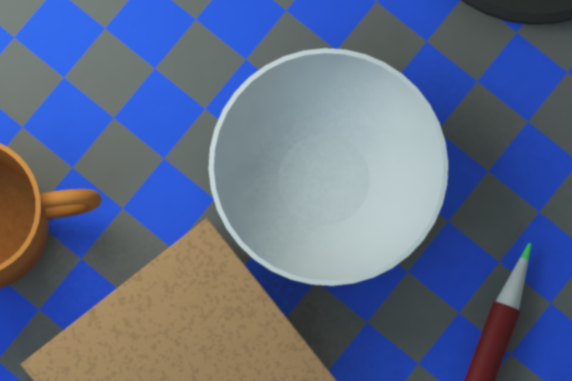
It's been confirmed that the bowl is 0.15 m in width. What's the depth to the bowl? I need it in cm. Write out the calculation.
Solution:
Actual size ≈ 15.0 cm (your figure)
Opposite edges: (222, 219), (434, 114)
Size in the image = √((434 - 222)² + (219 - 114)²) = 237 px
Focal length ≈ 2670 px
Distance = focal length × actual size / size in the image = 2670 × 15.0 / 237 = 169.0 cm
